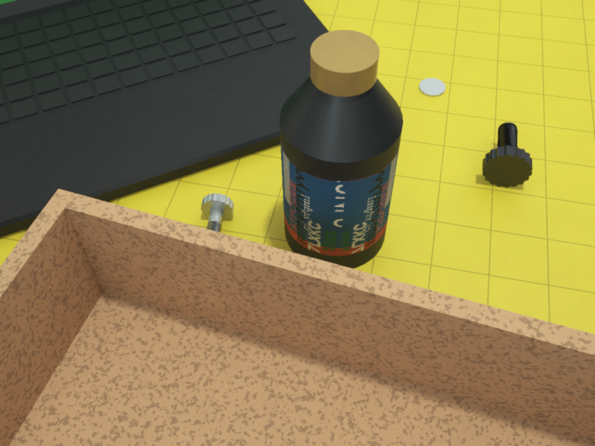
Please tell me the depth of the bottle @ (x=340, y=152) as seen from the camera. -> 0.288 m
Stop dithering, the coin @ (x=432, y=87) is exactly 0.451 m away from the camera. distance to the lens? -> 0.451 m
